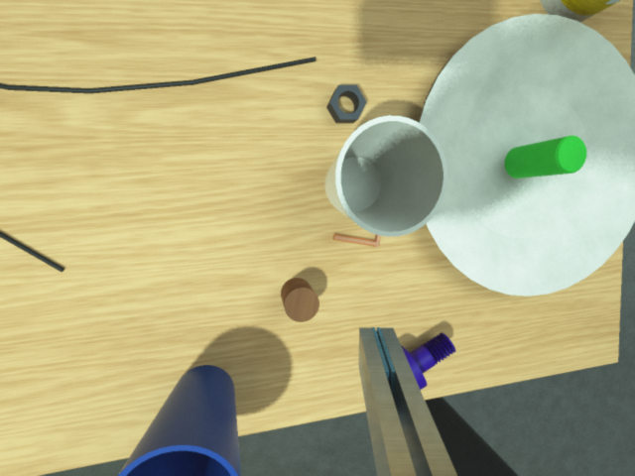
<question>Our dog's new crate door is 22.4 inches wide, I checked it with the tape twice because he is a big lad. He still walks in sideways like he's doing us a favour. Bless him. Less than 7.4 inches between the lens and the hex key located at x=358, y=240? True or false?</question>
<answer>False</answer>
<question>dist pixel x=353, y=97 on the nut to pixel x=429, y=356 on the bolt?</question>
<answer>It's about 8.7 inches.</answer>
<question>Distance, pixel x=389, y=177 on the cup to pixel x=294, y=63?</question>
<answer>~4.5 inches</answer>
